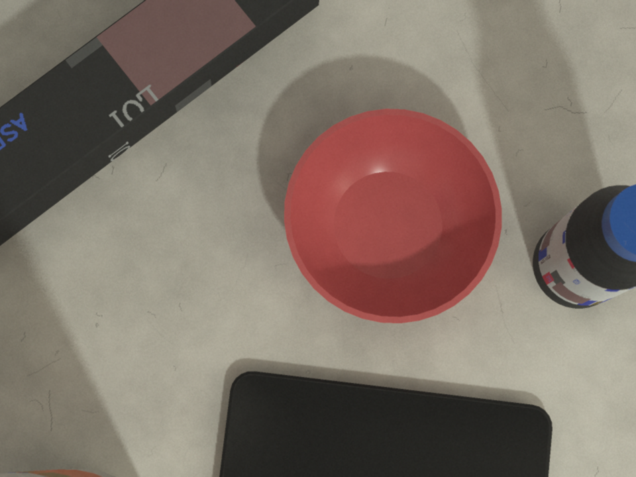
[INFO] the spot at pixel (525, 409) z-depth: 63.1 cm
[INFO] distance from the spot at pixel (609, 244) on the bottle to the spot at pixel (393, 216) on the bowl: 13.6 cm
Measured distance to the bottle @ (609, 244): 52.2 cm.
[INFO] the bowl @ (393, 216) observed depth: 62.6 cm
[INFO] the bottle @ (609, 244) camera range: 52.2 cm
